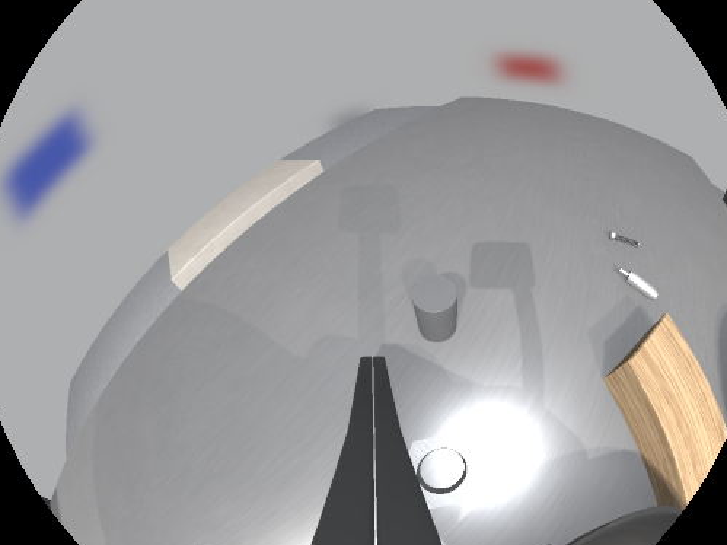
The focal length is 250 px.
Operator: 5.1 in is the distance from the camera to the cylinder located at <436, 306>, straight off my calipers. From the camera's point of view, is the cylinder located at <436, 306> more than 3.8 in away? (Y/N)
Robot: Y
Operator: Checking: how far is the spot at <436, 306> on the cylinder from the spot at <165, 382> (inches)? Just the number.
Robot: 11.6
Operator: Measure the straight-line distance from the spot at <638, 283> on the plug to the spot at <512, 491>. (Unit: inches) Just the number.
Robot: 7.2
